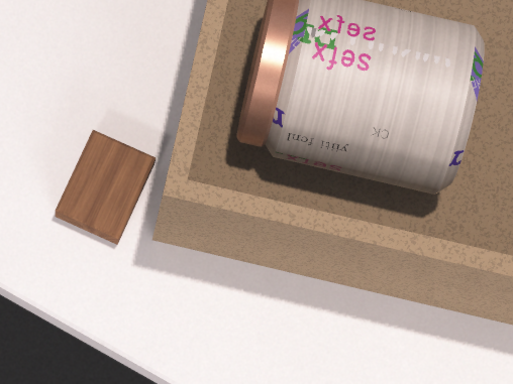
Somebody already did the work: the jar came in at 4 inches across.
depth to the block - 45.1 inches
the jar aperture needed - 4 inches
